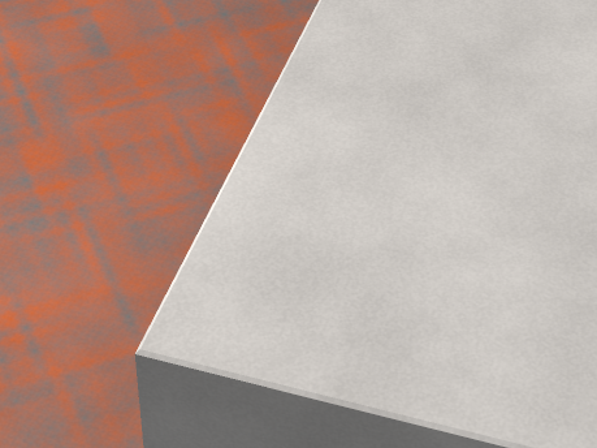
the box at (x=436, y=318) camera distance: 34 cm
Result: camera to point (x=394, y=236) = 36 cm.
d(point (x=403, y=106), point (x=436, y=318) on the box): 6 cm
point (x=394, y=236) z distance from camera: 36 cm
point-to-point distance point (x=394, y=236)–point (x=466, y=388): 4 cm
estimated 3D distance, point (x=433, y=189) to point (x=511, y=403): 6 cm
